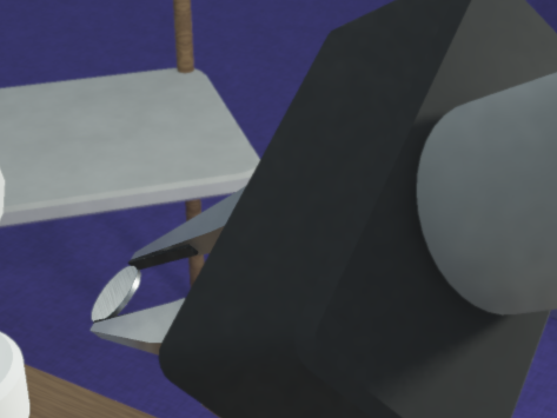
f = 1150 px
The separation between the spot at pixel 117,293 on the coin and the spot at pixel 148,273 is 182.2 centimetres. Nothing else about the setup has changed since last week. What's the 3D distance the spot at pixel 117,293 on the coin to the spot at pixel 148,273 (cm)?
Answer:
182.2 centimetres
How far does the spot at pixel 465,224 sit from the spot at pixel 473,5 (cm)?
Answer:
6.2 centimetres
